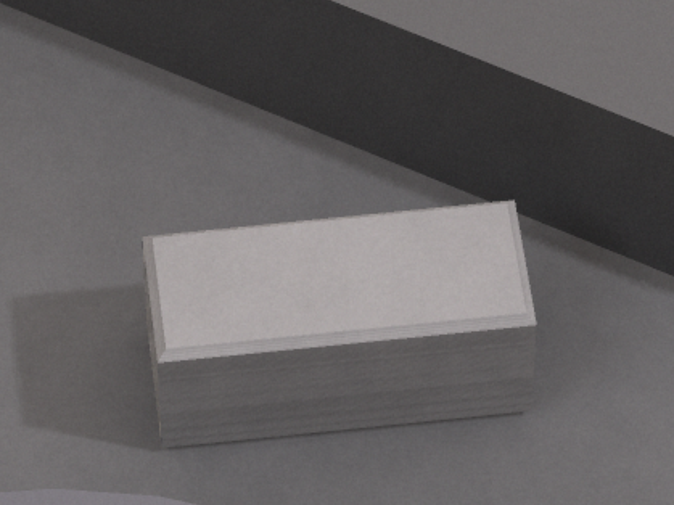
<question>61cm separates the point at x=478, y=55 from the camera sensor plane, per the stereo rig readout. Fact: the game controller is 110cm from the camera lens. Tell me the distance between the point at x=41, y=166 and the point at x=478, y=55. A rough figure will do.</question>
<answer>About 7cm</answer>
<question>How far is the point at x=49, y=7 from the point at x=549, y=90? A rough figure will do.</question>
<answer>About 8cm</answer>
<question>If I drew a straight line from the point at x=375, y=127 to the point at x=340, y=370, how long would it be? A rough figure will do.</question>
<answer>About 5cm</answer>
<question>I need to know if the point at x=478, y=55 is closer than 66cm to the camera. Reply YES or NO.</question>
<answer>YES</answer>
